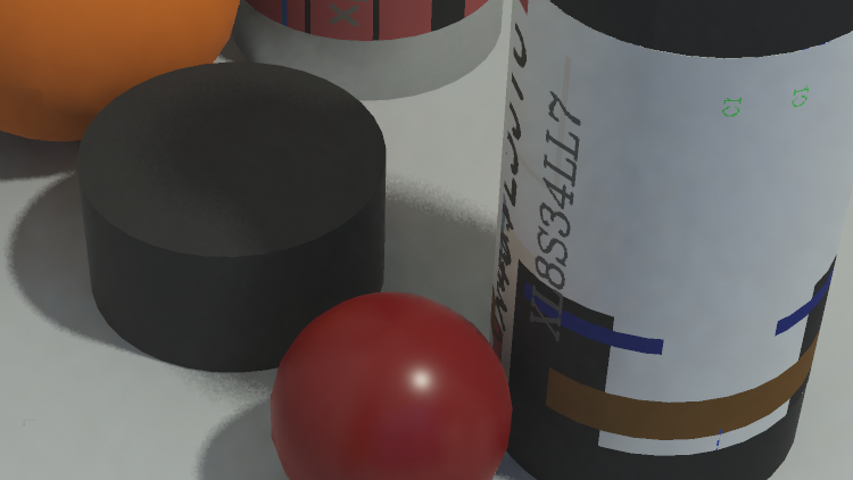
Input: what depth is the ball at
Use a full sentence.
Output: The distance between the lens and the ball is 32.4 cm.
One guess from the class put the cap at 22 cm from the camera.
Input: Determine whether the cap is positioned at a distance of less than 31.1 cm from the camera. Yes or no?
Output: no
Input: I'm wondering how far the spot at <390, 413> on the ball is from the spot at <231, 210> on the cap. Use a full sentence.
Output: Measured in 3D, the distance from the spot at <231, 210> on the cap to the spot at <390, 413> on the ball is 6.2 cm.
